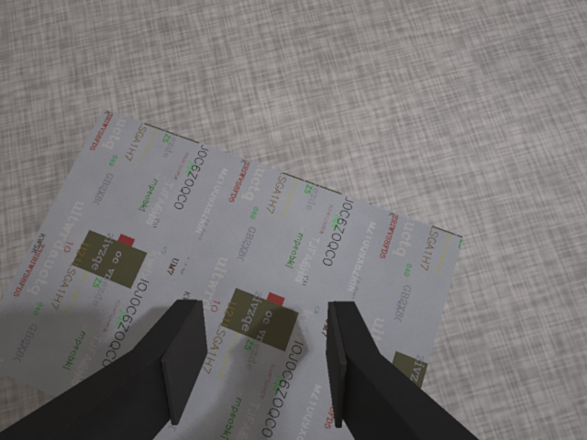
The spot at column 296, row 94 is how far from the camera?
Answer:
5.8 inches.
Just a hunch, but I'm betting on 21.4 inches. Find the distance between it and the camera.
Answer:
5.8 inches.
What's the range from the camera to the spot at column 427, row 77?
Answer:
5.8 inches.
